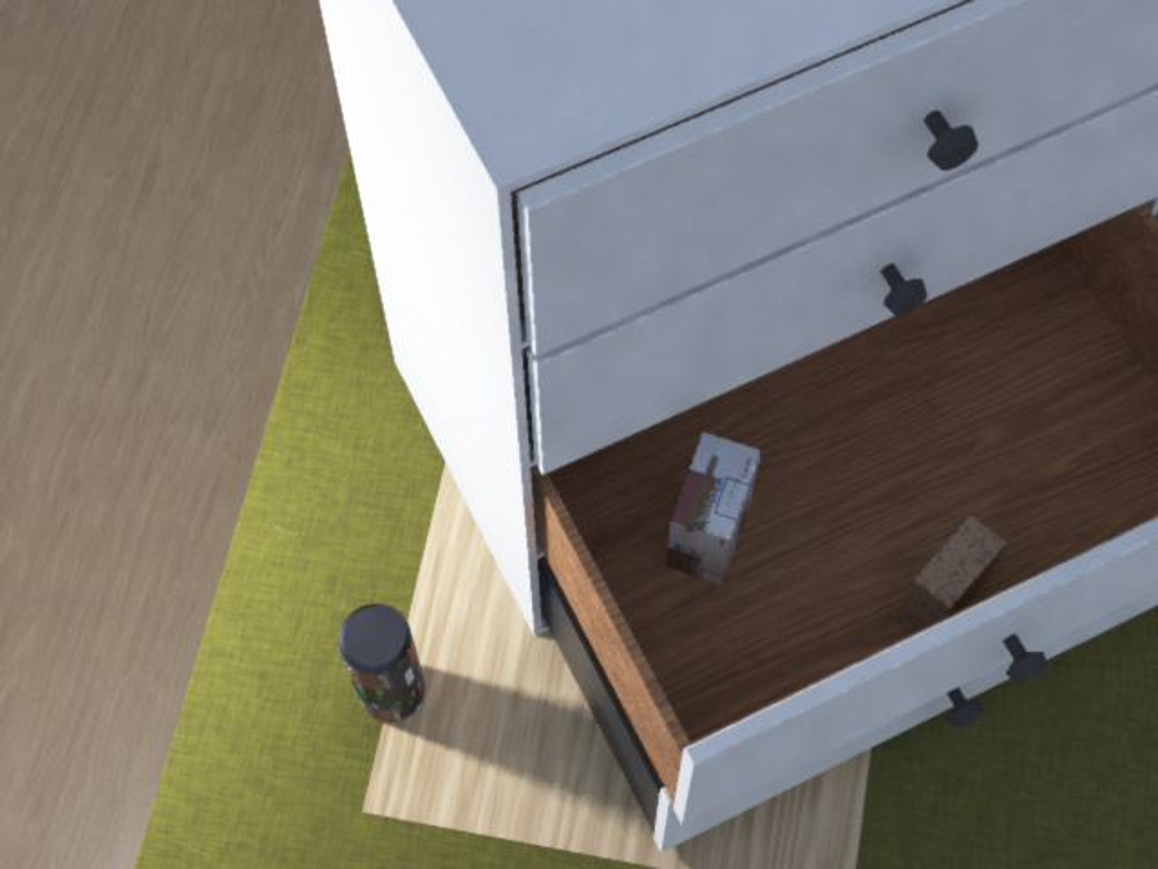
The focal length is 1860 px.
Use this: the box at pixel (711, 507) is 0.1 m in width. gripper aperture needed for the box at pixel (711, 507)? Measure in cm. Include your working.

Real size = 10.0 cm (given)
No estimate is needed, so the answer is 10.0 cm.
